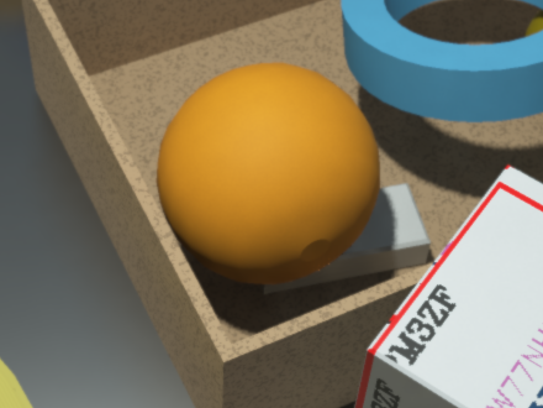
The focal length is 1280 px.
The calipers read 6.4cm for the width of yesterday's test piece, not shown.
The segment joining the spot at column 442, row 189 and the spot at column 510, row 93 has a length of 8.2cm.
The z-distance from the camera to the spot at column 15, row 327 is 51.2cm.
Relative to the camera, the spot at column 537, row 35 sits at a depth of 49.4cm.
